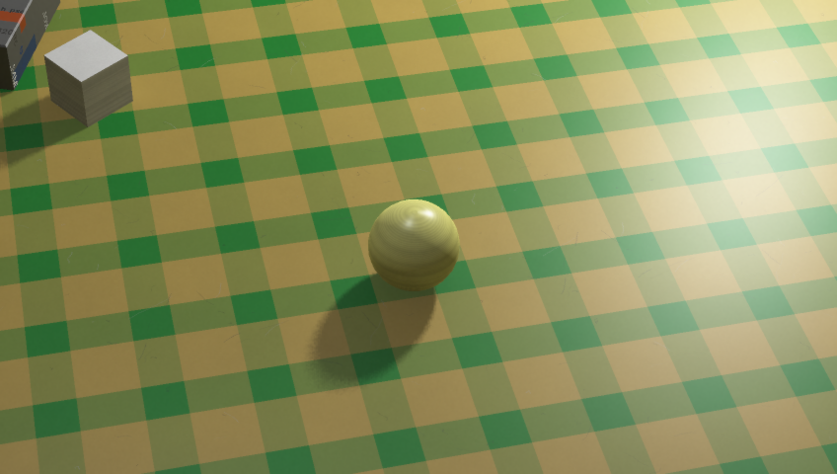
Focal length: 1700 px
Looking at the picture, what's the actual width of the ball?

3.9 centimeters

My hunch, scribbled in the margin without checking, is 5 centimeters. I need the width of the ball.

3.9 centimeters

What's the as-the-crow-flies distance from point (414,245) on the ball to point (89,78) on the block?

19.1 centimeters

